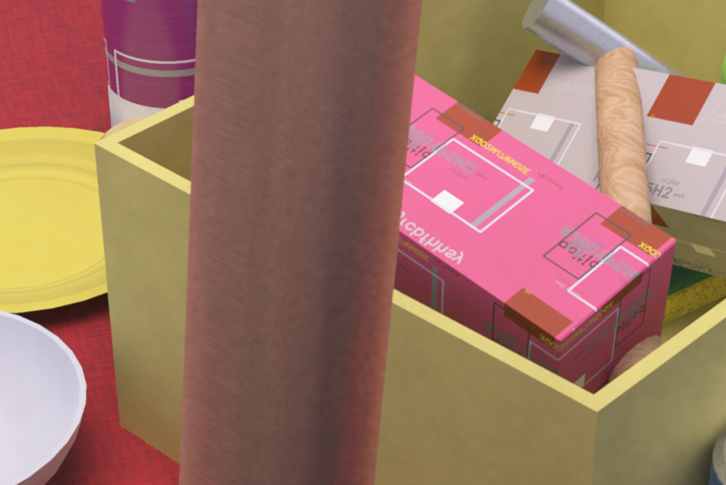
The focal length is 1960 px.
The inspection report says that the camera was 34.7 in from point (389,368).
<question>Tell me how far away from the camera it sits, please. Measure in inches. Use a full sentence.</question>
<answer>Measured from the camera, point (389,368) is 34.7 in away.</answer>
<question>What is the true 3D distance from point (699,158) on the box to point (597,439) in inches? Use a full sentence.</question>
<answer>The distance from point (699,158) on the box to point (597,439) is 11.5 in.</answer>
